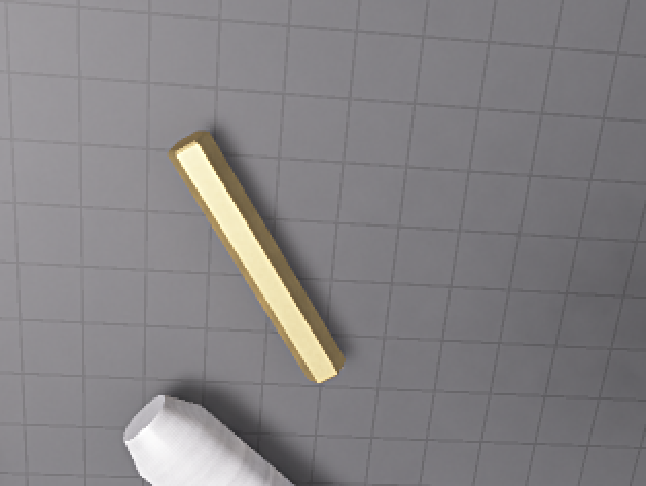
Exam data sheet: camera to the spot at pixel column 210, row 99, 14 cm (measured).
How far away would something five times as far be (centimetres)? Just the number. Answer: 70
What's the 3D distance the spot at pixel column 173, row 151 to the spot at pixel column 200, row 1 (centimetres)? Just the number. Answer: 2
